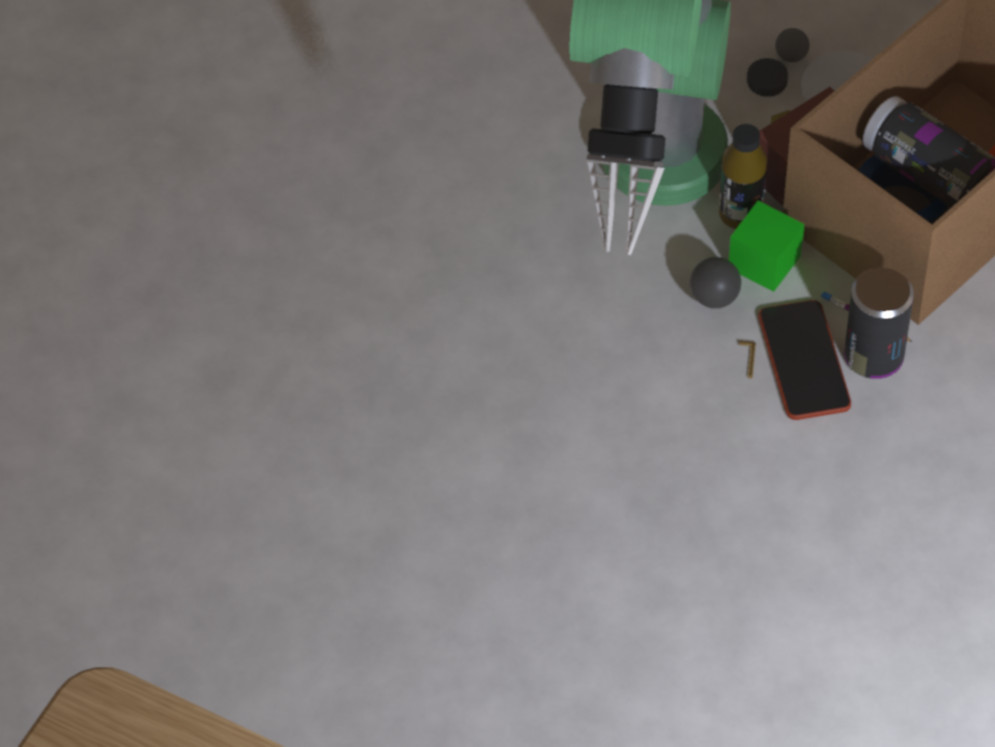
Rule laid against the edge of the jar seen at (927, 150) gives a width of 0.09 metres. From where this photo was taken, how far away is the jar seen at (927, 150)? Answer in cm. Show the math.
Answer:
Physical size = 9.0 cm (given)
Edges: (909, 179), (945, 125)
Apparent size = sqrt((945 - 909)**2 + (179 - 125)**2) = 65 px
Focal length ~ 3370 px
Depth = focal length * physical size / apparent size = 3370 * 9.0 / 65 = 466.6 cm
